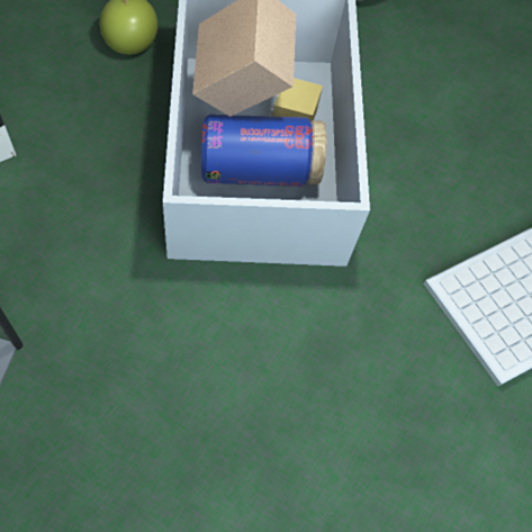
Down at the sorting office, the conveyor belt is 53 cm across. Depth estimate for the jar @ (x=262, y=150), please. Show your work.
Actual size ≈ 7.5 cm
Edges: (262, 185), (265, 116)
Size in the image = √((265 - 262)² + (185 - 116)²) = 69 px
Focal length ≈ 720 px
Distance from the camera = focal length × actual size / size in the image = 720 × 7.5 / 69 = 78.3 cm
